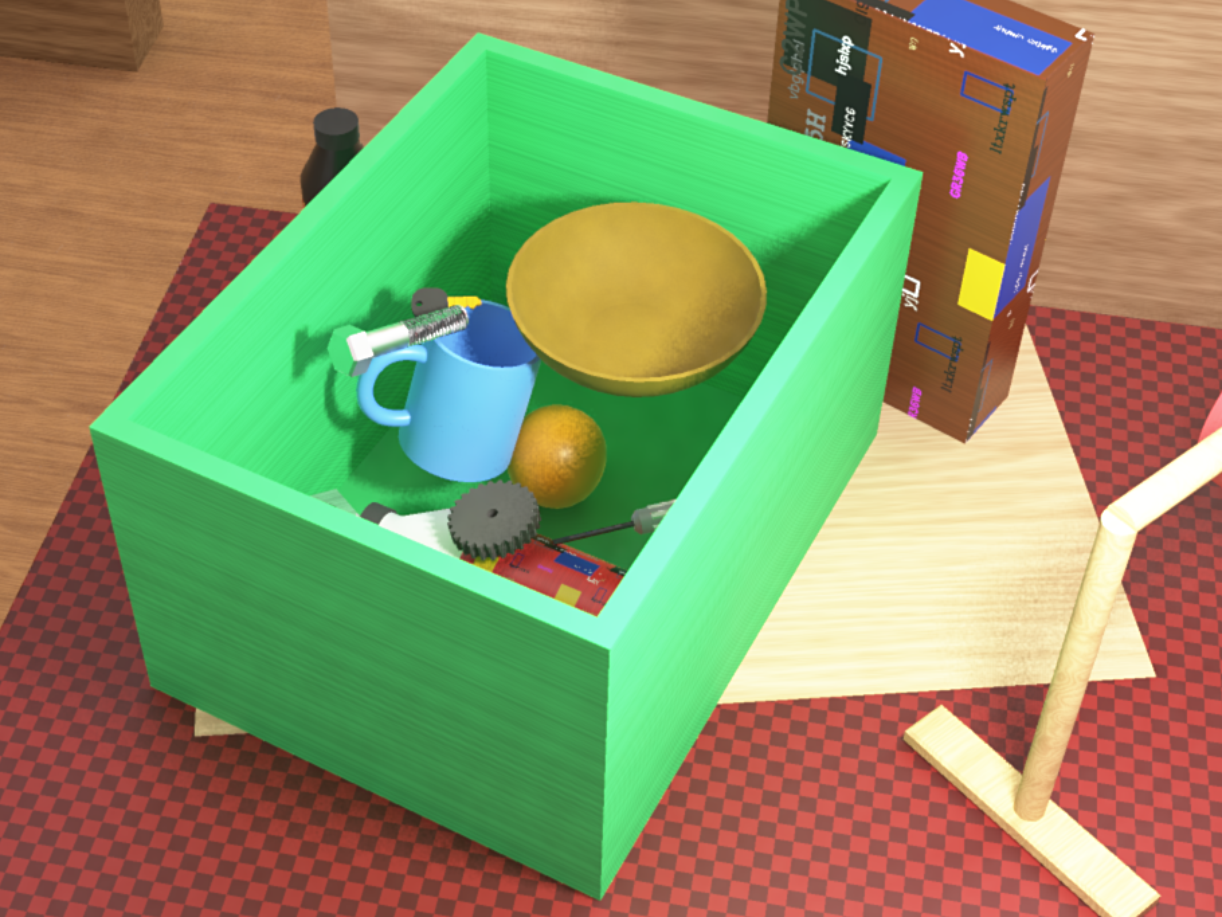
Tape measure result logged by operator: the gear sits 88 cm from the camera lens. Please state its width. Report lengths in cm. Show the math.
Depth: about 88.0 cm (your figure)
Edge pixels: (452, 534), (537, 505)
Span in pixels = sqrt((537 - 452)^2 + (534 - 505)^2) = 90 px
Focal length: about 1950 px
Physical span = depth * span in pixels / focal length = 88.0 * 90 / 1950 = 4.1 cm
